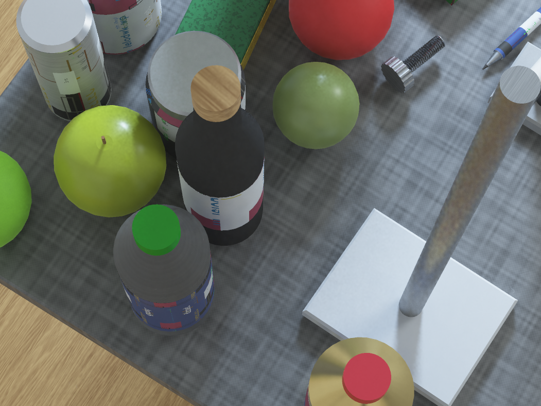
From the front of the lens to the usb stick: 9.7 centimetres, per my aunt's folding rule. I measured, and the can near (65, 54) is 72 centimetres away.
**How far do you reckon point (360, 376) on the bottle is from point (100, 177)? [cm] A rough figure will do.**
21

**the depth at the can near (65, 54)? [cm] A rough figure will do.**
72

